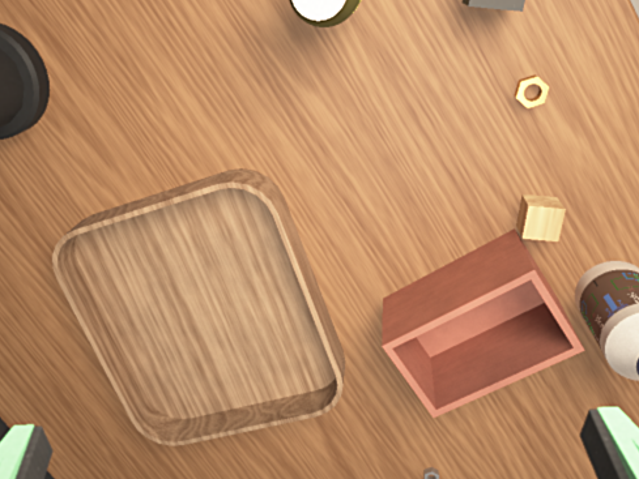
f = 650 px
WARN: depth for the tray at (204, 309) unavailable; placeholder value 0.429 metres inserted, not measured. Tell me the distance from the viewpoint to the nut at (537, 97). 0.466 metres.
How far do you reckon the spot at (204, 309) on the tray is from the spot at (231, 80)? 0.201 metres.
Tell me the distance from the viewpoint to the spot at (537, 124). 0.479 metres.
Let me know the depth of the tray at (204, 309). 0.564 metres.
